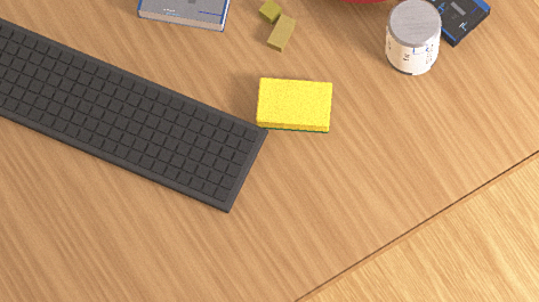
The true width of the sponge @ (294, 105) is 7 cm.
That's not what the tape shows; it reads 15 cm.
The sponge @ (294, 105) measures 15 cm across.
